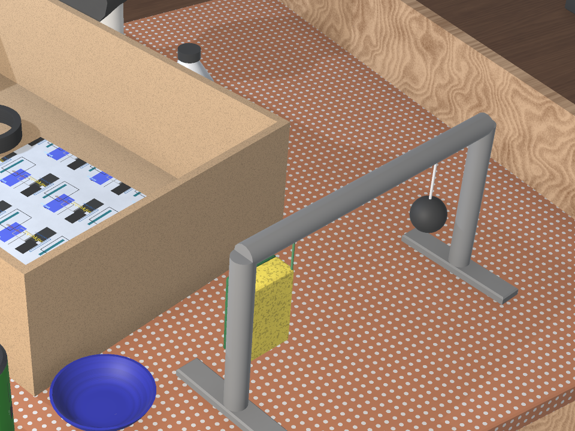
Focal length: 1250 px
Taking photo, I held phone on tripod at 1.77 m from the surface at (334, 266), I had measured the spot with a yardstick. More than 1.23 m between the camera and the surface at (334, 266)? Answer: yep
